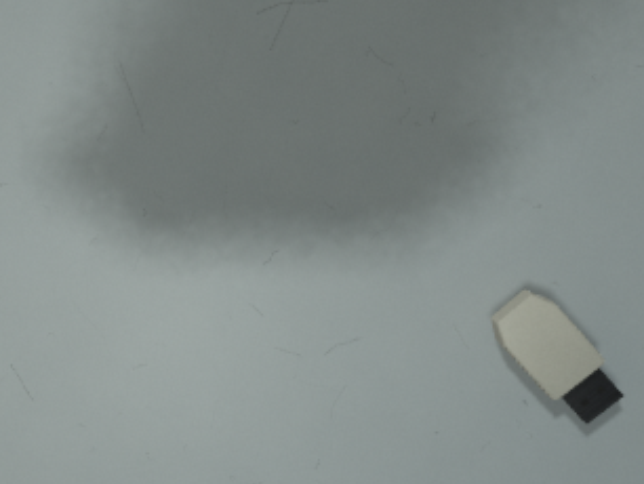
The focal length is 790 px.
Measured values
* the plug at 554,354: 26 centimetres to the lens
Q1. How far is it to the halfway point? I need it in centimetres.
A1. Going by the figure you gave, it's 13 cm.

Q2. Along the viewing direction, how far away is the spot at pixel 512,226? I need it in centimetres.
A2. 26.2 cm from the camera.

